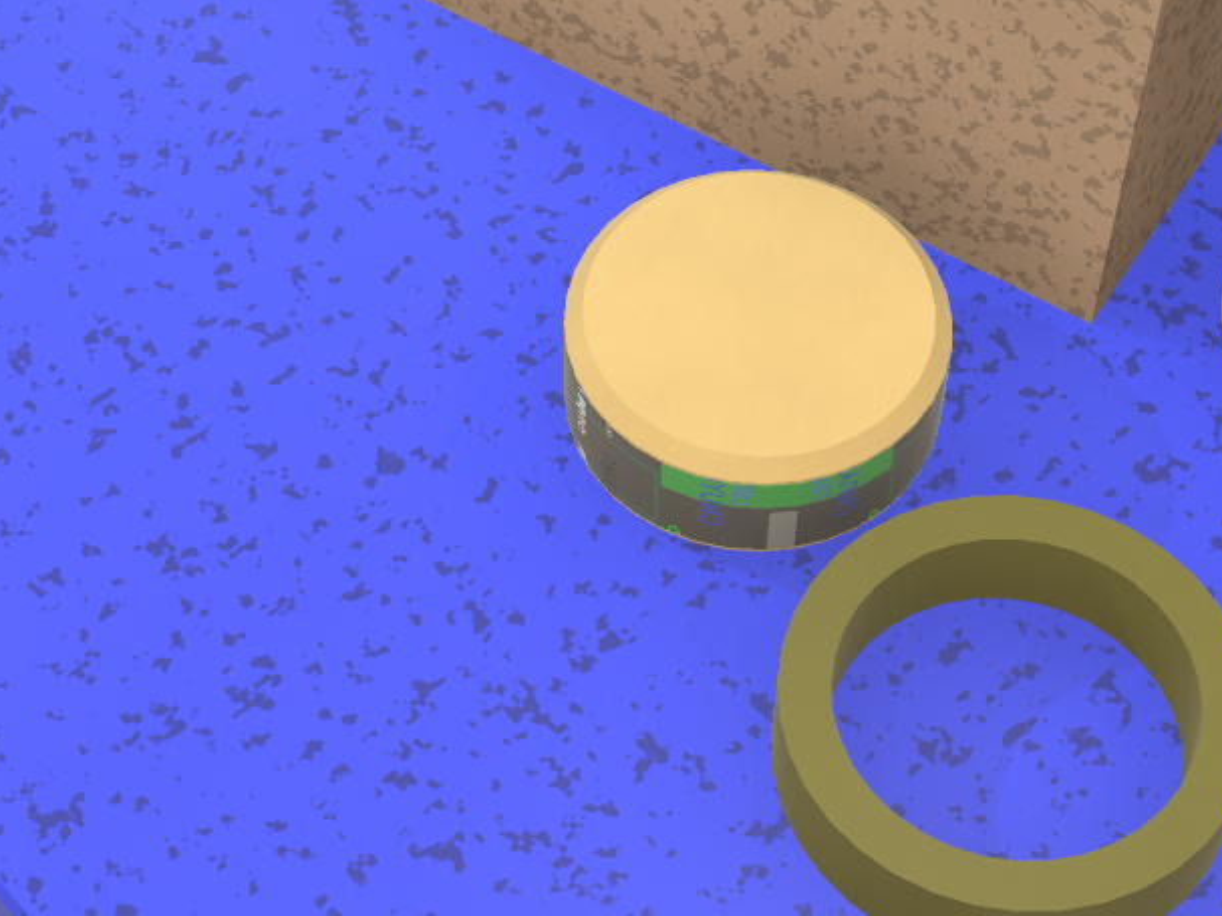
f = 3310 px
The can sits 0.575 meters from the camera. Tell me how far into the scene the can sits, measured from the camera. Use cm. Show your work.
Distance ≈ 57.5 cm (given)
Answer: 57.5 cm
